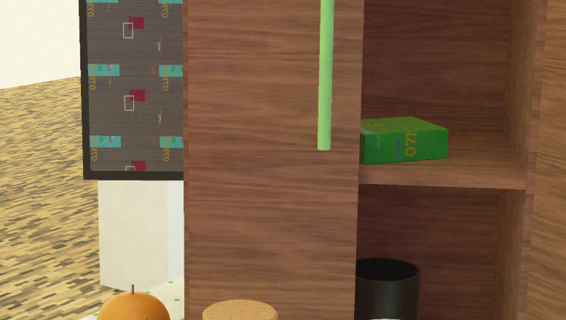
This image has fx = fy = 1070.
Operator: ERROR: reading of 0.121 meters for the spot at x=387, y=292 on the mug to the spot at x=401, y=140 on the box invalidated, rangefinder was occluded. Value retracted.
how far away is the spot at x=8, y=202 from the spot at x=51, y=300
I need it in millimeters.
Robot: 1139 mm
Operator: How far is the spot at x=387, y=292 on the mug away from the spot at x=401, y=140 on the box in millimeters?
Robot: 160 mm
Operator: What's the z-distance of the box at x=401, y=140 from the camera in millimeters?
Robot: 959 mm
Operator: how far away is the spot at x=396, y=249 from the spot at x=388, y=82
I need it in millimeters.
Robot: 181 mm
